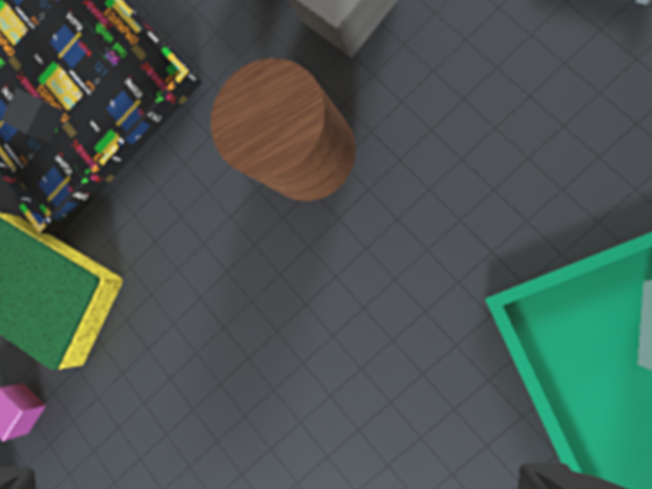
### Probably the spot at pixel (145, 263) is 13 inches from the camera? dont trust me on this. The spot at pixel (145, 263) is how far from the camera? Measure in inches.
Roughly 14.1 inches.

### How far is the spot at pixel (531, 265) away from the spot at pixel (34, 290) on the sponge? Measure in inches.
Roughly 10.6 inches.

